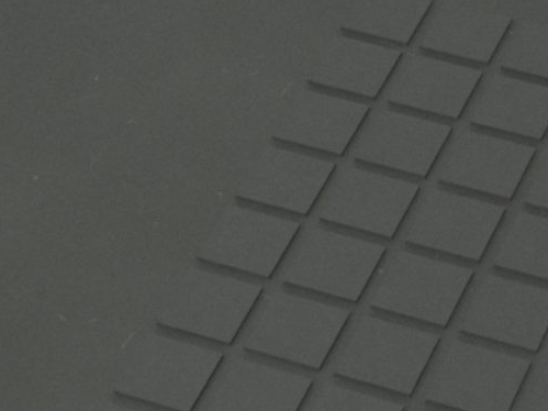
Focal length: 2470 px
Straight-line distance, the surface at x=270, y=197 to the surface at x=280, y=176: 0.6 centimeters.
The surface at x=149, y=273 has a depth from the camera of 50.3 centimeters.
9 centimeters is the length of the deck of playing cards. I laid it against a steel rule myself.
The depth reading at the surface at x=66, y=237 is 51.1 centimeters.
